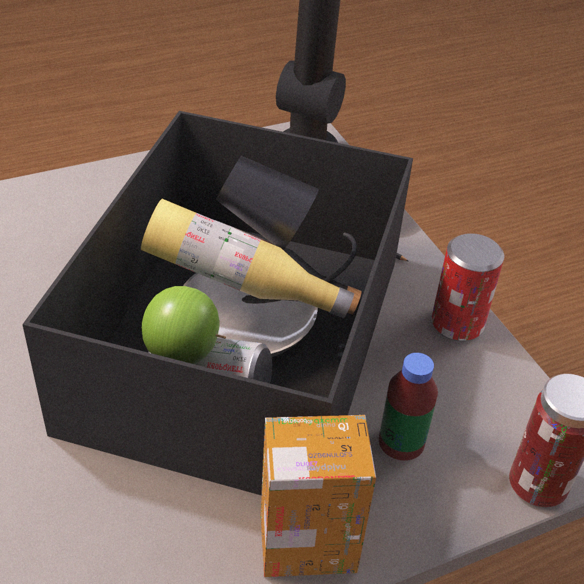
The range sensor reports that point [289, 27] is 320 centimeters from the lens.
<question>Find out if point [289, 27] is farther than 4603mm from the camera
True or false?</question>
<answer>false</answer>
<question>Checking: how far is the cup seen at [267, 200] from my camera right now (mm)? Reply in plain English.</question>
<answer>Depth: 976mm.</answer>
